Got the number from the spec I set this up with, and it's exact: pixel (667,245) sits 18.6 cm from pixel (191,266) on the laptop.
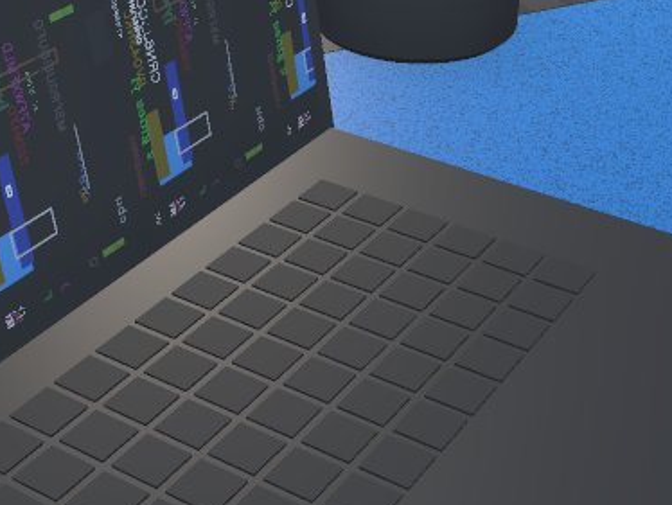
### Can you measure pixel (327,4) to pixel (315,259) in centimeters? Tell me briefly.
I get 23 cm.

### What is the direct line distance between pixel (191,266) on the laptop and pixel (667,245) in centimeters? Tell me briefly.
Straight line: 18.6 cm.

